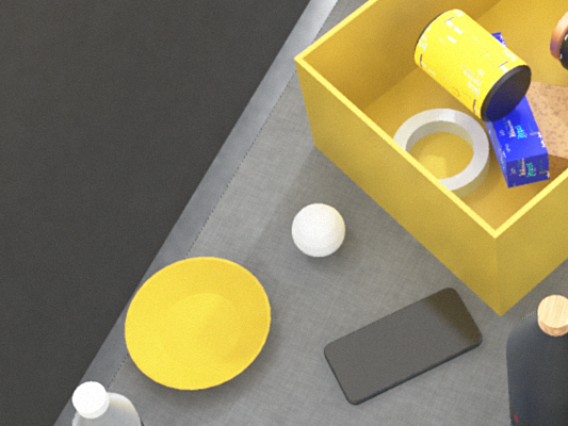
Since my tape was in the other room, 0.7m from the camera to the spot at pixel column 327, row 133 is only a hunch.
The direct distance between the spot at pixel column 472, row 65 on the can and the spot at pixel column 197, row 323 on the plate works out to 0.4m.
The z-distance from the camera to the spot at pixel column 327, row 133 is 1.8m.
